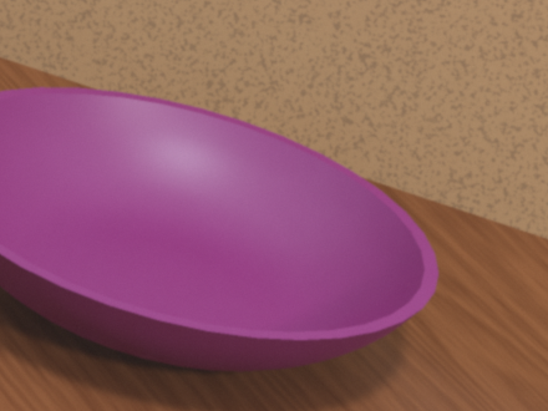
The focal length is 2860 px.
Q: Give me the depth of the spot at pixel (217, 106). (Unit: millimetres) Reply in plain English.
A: Roughly 687 mm.
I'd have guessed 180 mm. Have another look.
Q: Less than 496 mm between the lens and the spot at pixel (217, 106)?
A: No.
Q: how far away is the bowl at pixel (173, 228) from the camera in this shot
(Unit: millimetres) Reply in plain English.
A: 620 mm, roughly.
